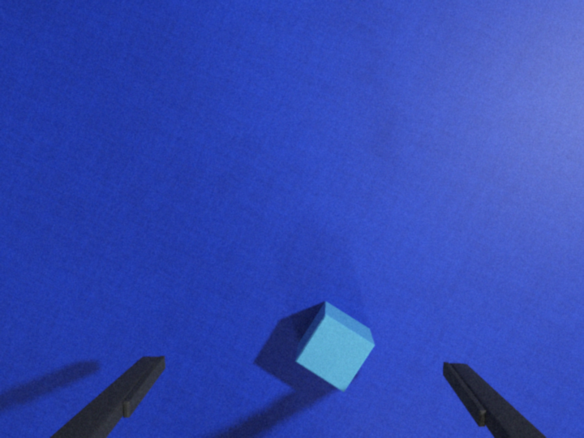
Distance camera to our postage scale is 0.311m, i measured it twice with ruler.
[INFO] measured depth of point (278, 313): 0.188m
